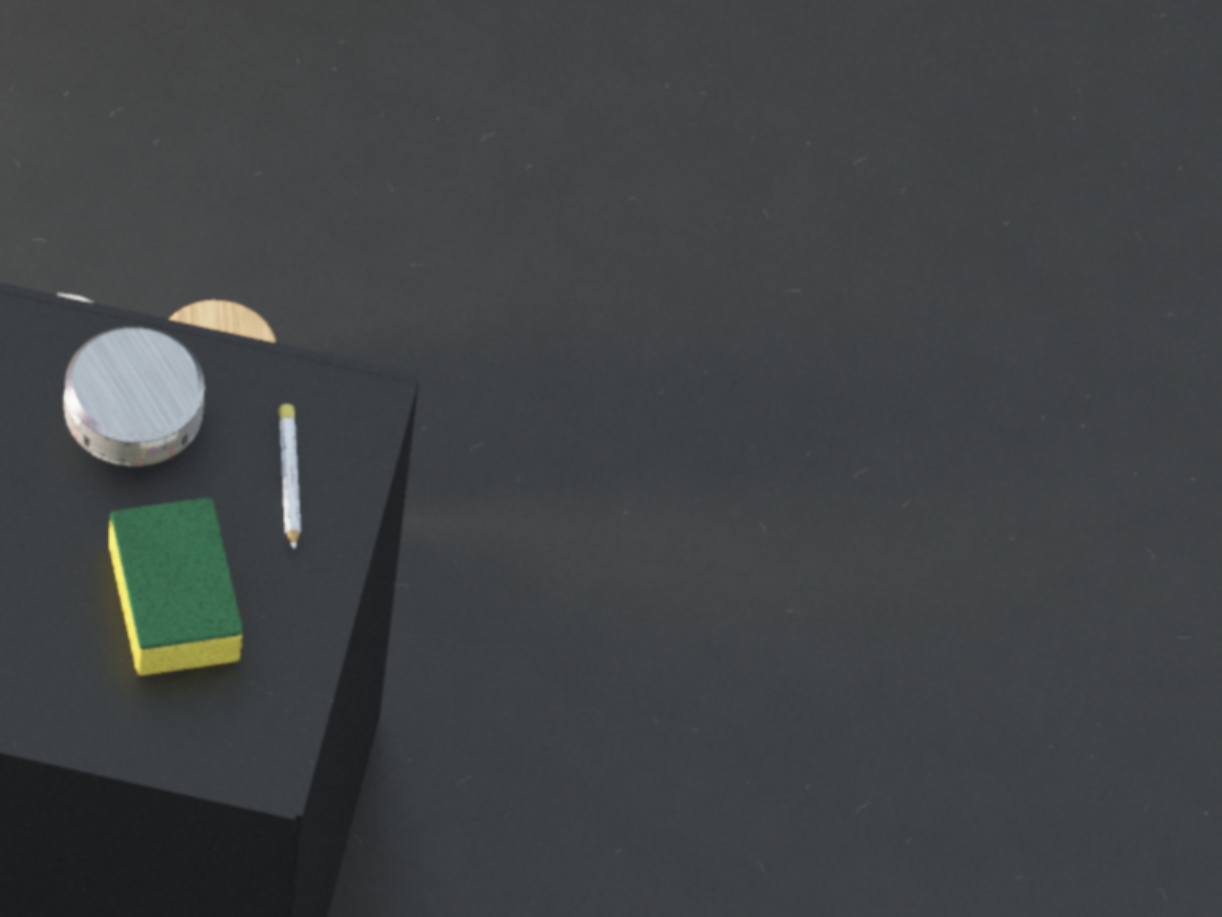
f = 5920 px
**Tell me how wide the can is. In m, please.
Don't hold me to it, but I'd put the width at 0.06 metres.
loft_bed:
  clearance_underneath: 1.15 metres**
0.08 metres

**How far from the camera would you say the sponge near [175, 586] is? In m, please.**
3.53 metres

